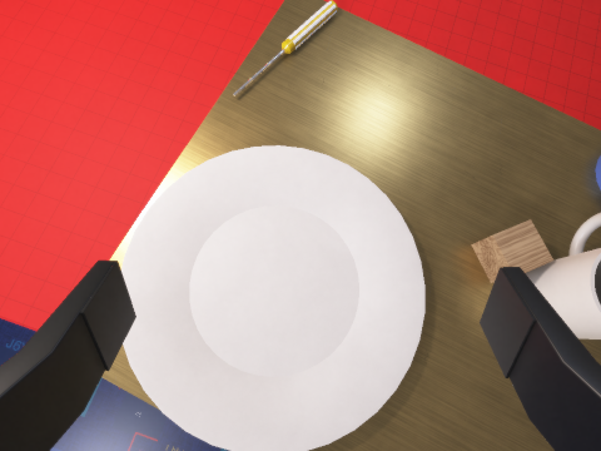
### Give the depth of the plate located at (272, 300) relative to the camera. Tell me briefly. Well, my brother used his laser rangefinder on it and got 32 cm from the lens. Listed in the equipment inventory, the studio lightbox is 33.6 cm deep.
Relative to the camera, the plate located at (272, 300) sits at a depth of 32 cm.

